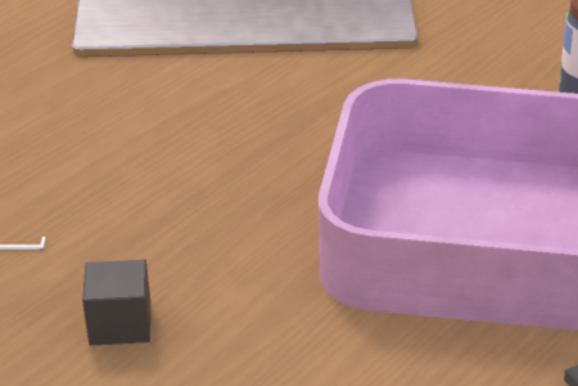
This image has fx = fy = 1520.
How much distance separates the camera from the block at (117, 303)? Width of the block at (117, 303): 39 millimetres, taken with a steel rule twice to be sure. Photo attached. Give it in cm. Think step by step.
Actual span ≈ 3.9 cm, as given
Edges: (82, 304), (149, 300)
Apparent span = √((149 − 82)² + (304 − 300)²) = 67 px
Depth = focal length × actual span / apparent span = 1520 × 3.9 / 67 = 88.5 cm
